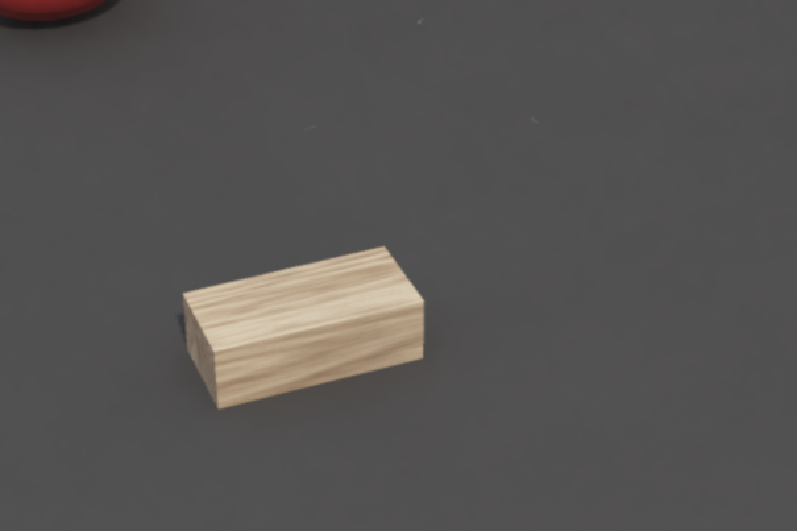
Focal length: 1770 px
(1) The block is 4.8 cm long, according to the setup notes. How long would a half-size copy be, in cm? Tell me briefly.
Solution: That would be 2.4 cm.
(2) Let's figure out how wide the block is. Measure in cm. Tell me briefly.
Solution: The block measures 2.5 cm across.
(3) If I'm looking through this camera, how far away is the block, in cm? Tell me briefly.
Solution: In camera coordinates, the block has a depth of 35.1 cm.
